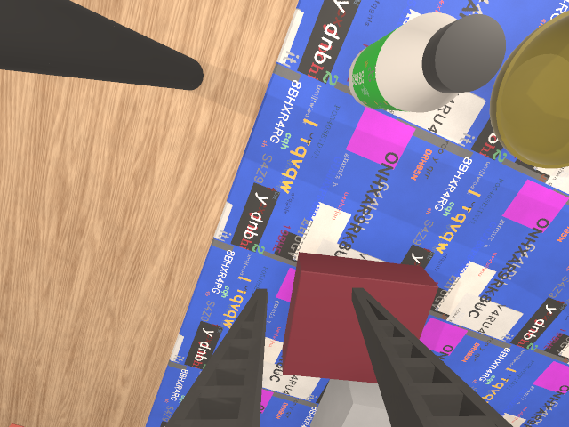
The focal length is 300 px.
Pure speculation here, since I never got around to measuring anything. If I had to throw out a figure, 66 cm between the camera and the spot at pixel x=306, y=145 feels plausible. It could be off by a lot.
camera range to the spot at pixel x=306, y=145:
27 cm.
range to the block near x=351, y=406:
30 cm.
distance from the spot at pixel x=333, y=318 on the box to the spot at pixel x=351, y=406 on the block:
9 cm.
